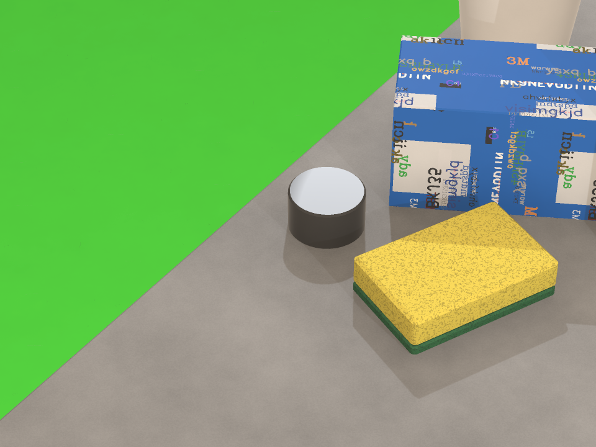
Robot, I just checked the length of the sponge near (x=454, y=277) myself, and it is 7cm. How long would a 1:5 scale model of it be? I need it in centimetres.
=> 1.4cm
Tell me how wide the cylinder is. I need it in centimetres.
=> about 3.1cm
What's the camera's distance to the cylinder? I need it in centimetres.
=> about 69.5cm
